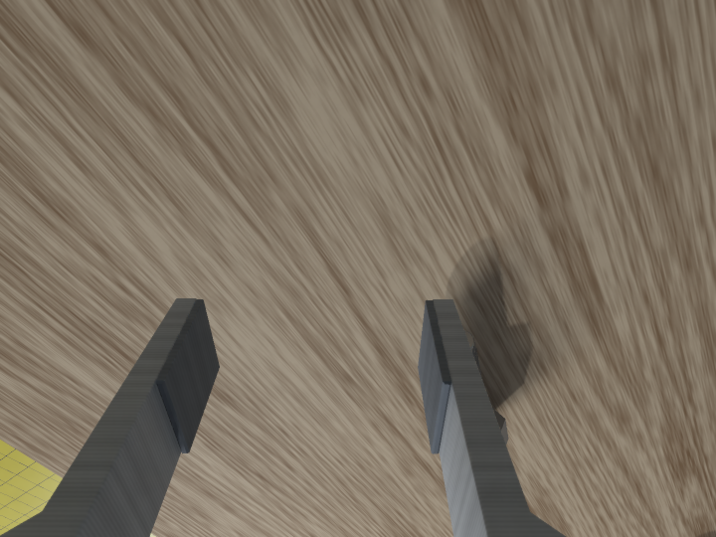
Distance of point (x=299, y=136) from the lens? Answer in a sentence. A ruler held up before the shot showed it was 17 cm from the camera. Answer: I'll go with the given 17 cm.
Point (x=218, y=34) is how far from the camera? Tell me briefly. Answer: 15.1 cm.
